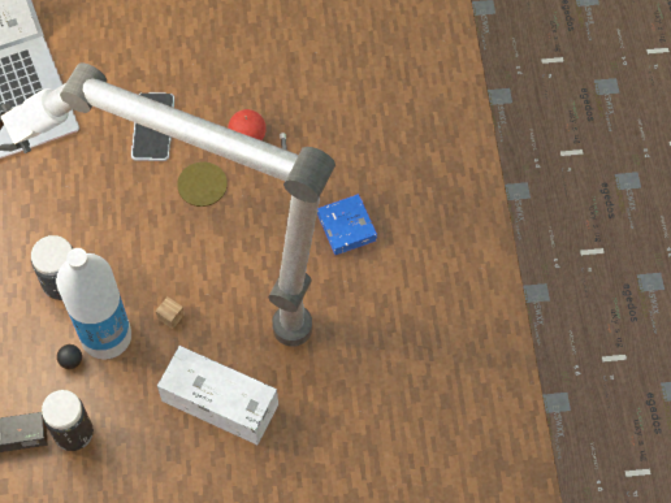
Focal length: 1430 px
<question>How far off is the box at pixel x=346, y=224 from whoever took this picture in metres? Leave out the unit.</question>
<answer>2.5</answer>
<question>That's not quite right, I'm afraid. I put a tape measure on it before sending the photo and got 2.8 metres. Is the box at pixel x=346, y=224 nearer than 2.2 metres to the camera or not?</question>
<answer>no</answer>
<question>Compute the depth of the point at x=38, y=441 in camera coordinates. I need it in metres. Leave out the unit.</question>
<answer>2.6</answer>
